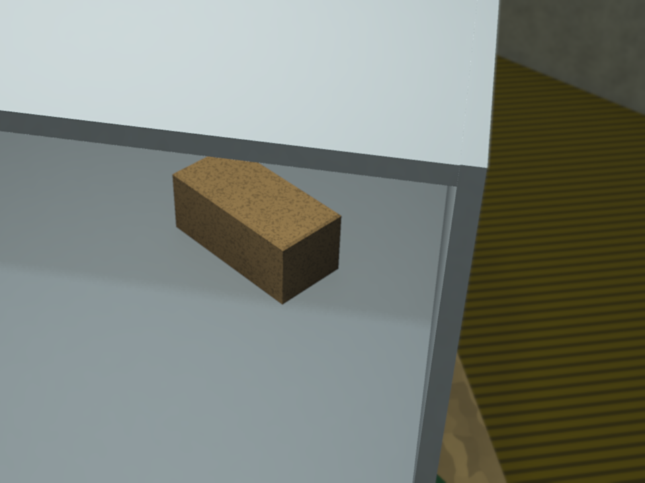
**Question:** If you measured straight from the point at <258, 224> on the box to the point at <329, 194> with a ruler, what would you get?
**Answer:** 0.066 m

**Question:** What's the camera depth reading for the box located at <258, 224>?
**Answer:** 0.373 m

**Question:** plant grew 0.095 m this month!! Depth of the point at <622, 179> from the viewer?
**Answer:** 2.906 m

